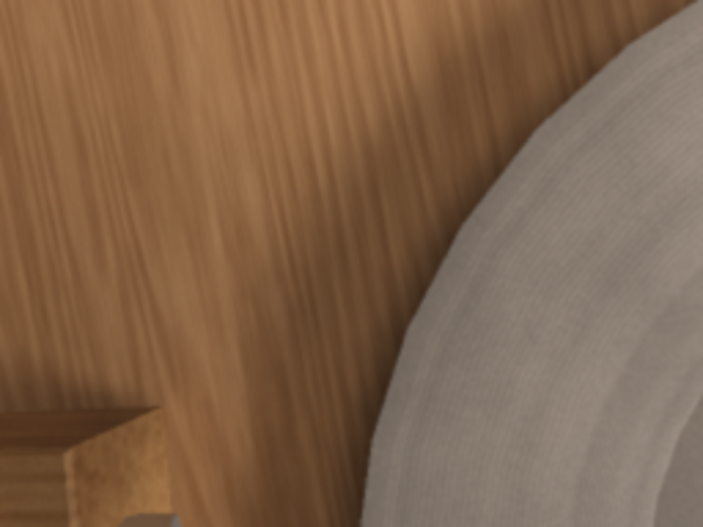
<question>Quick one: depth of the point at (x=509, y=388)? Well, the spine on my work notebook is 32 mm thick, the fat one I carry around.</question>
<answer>159 mm</answer>
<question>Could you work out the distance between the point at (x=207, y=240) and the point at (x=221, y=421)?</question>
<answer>34 mm</answer>
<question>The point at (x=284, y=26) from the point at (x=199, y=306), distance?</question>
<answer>53 mm</answer>
